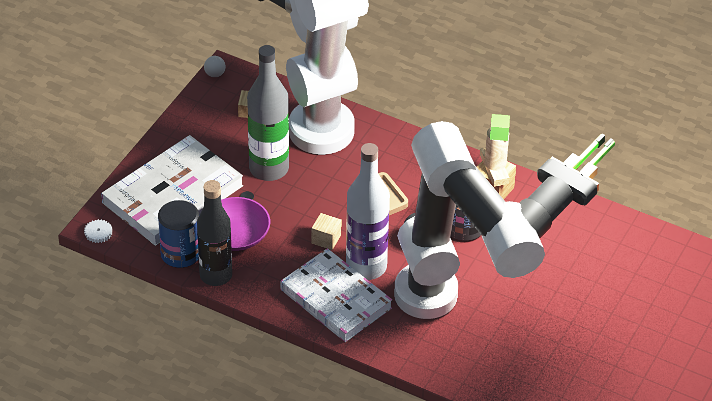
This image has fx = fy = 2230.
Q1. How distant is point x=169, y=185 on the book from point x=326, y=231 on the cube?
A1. 0.3 m

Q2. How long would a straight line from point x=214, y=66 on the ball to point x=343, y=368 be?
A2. 0.9 m

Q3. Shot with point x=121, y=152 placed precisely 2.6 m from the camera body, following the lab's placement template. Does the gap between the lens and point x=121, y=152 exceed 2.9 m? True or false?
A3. false

